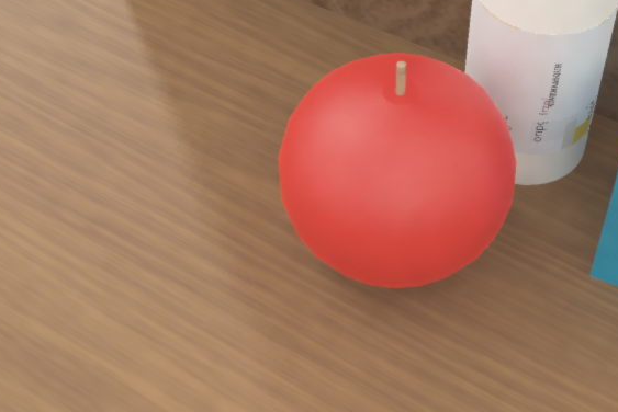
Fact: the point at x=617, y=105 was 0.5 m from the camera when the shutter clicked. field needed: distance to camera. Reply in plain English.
Depth: 0.5 m.
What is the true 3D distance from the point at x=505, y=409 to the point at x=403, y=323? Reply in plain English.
I get 0.054 m.
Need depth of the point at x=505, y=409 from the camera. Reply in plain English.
That's 0.413 m.
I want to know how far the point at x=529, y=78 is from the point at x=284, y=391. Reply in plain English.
It comes to 0.156 m.
